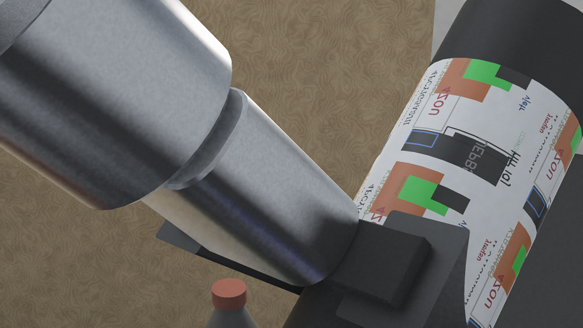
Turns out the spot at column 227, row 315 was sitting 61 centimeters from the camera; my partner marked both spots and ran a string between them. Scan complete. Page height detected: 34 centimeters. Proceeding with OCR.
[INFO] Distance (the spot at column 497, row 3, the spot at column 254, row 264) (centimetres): 16.7
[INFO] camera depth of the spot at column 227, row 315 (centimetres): 61
